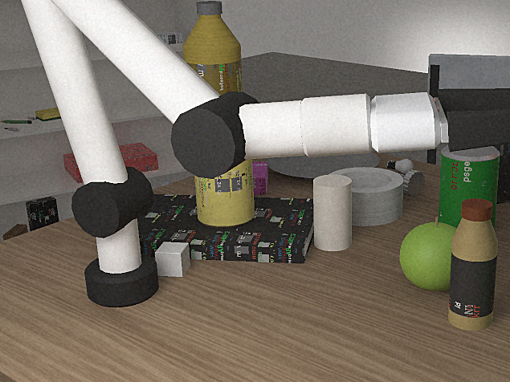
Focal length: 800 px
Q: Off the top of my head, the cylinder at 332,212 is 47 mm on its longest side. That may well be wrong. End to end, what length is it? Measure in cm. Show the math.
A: Depth ≈ 99.6 cm
Edge pixels: (332, 174), (332, 250)
Apparent span = 250 - 174 = 76 px
True span = depth · apparent span / focal length = 99.6 · 76 / 800 = 9.5 cm
